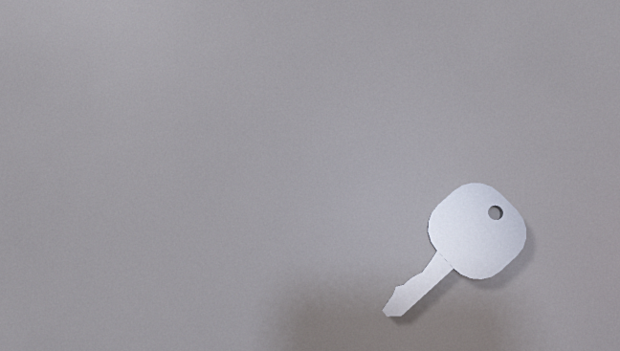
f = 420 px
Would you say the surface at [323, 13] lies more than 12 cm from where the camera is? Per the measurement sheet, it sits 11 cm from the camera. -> nope
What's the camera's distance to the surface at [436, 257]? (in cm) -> The surface at [436, 257] is at a depth of 9 cm.
